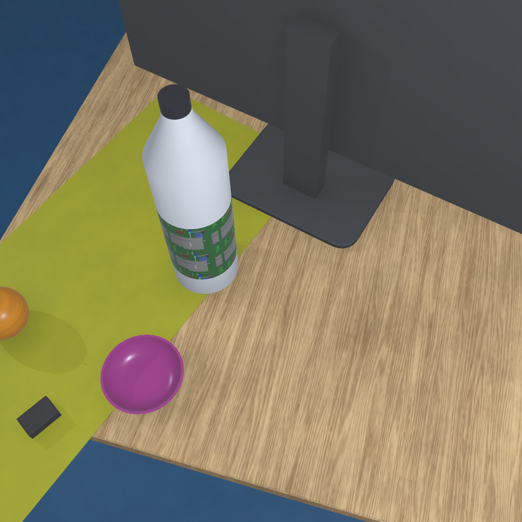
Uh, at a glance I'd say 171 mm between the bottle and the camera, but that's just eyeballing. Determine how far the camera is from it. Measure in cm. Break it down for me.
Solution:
True span ≈ 8.5 cm
Opposite edges: (153, 199), (229, 177)
Span in the image = √((229 − 153)² + (199 − 177)²) = 79 px
Focal length ≈ 590 px
Distance from the camera = focal length × true span / span in the image = 590 × 8.5 / 79 = 63.5 cm
